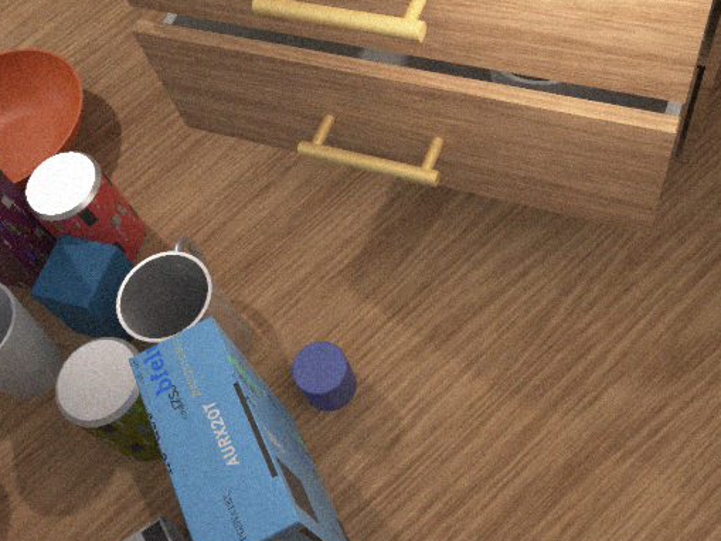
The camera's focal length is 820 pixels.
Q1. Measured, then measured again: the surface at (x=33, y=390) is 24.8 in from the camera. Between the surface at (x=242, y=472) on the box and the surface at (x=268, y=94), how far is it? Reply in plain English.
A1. Straight line: 9.4 in.

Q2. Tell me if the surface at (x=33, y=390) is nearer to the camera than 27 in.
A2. yep

